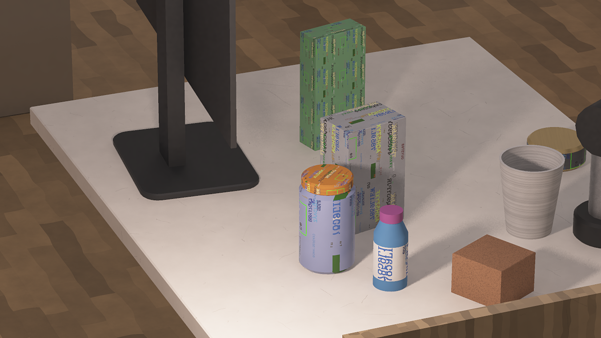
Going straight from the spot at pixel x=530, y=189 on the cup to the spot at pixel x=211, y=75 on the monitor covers 45 cm.
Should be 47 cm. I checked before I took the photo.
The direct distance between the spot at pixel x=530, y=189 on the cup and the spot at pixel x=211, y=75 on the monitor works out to 47 cm.
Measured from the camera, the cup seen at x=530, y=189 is 366 cm away.
